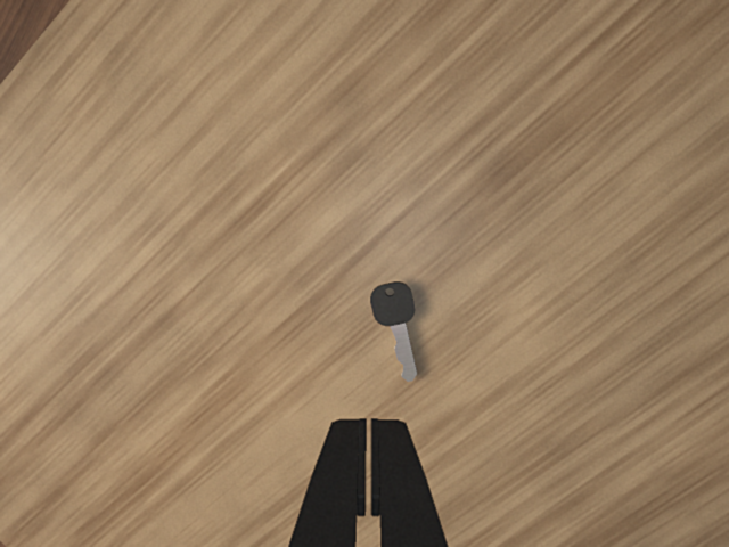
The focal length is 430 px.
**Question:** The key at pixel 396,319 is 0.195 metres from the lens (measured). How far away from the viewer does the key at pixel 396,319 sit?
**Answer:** 0.195 metres

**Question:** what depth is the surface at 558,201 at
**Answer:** 0.184 metres

